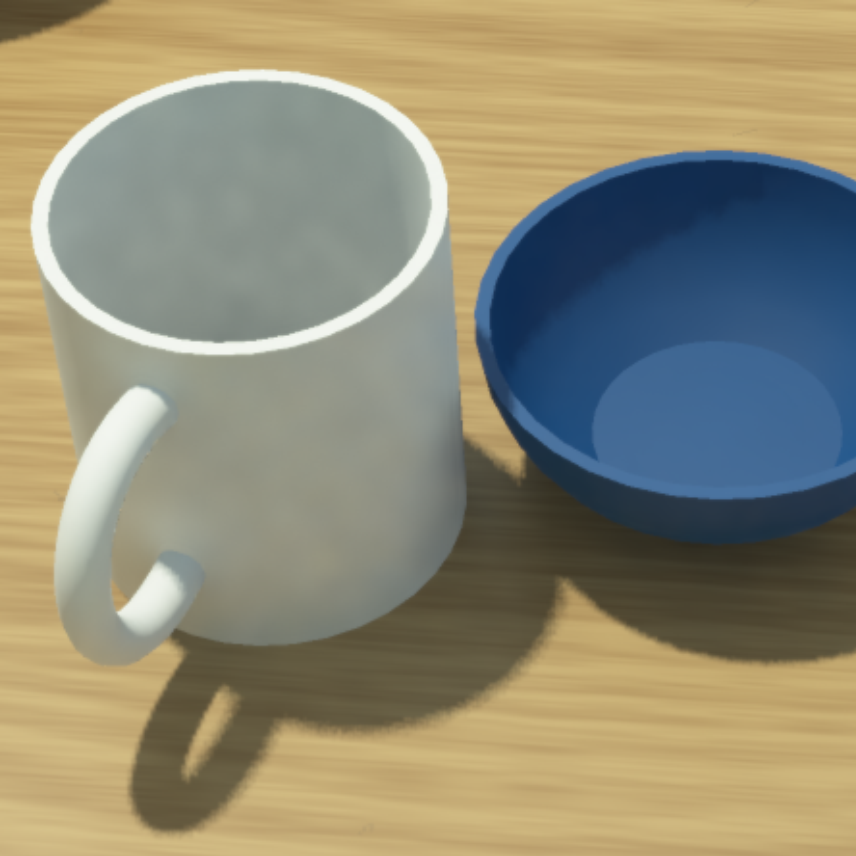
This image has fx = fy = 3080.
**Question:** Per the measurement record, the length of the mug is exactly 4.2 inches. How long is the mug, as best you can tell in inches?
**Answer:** 4.2

